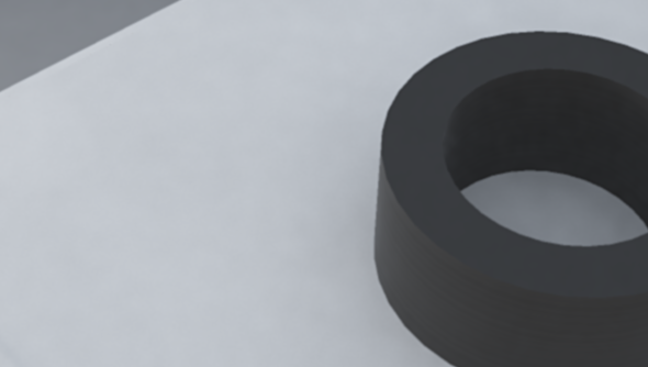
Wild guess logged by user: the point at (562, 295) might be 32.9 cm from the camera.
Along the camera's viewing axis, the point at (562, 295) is 38.2 cm out.
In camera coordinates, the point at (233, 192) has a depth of 47.2 cm.
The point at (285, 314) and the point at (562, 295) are 9.6 cm apart.
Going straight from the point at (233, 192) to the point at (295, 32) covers 8.7 cm.
